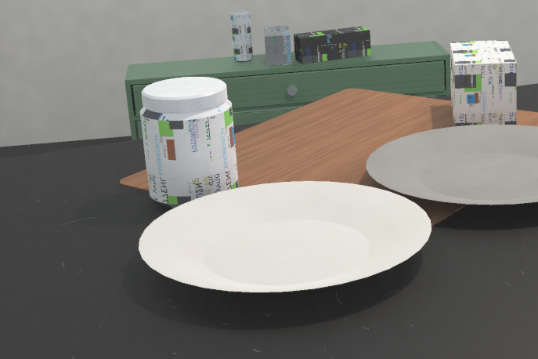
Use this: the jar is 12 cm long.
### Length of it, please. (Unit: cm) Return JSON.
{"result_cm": 12}

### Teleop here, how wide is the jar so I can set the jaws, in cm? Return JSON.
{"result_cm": 8.4}

